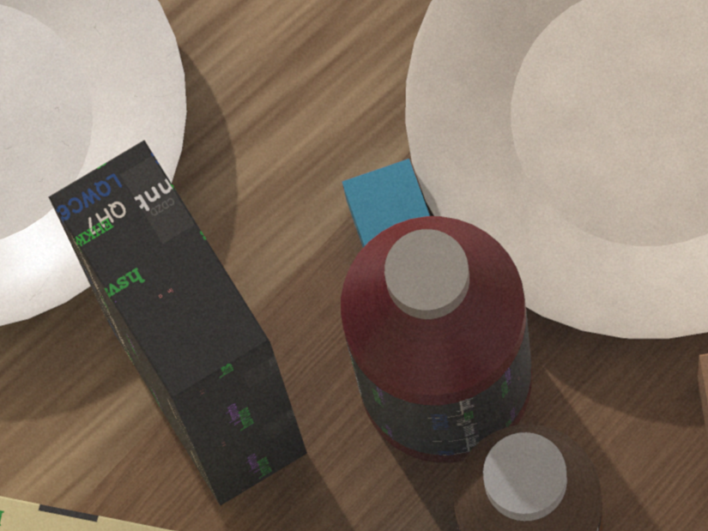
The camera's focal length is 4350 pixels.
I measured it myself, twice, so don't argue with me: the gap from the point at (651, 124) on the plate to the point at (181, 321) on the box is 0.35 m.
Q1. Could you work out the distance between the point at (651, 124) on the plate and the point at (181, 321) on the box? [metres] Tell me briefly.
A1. 0.35 m

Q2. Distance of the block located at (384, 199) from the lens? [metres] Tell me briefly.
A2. 2.16 m.

